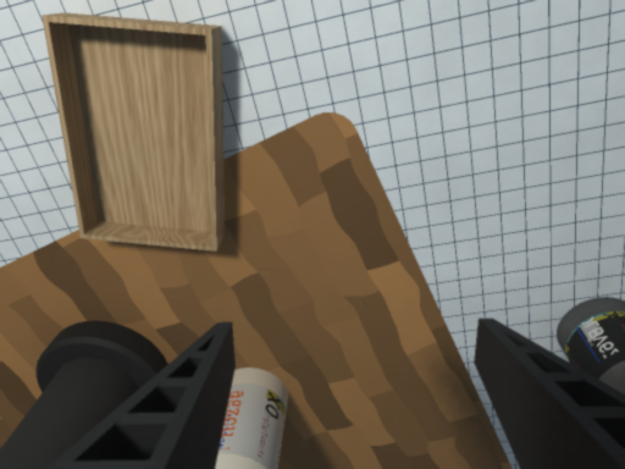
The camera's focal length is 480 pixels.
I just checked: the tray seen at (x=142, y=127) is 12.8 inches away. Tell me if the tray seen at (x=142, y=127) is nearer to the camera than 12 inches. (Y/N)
N
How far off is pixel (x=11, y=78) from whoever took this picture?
12.6 inches
